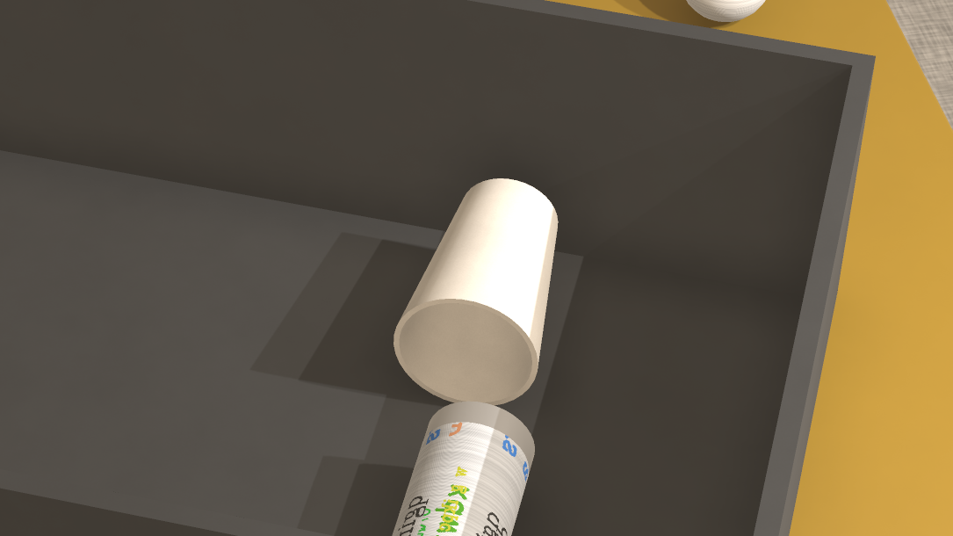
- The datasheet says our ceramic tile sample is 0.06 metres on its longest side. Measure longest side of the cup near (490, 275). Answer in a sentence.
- It measures roughly 0.12 metres.
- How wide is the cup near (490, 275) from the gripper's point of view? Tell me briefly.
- Approximately 0.07 metres.
